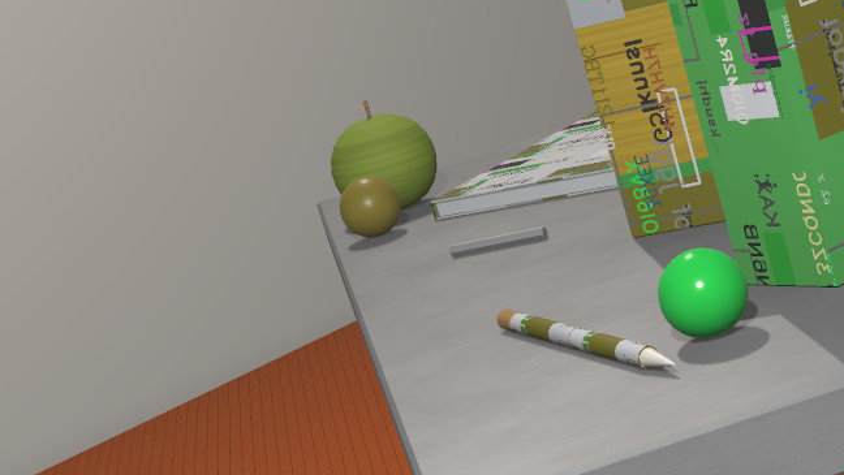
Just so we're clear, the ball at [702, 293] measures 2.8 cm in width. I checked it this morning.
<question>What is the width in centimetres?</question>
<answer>2.8 cm</answer>
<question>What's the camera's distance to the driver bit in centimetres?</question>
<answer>84.7 cm</answer>
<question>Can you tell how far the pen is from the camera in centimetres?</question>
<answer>62.9 cm</answer>
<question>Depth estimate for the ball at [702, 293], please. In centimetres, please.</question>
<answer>59.5 cm</answer>
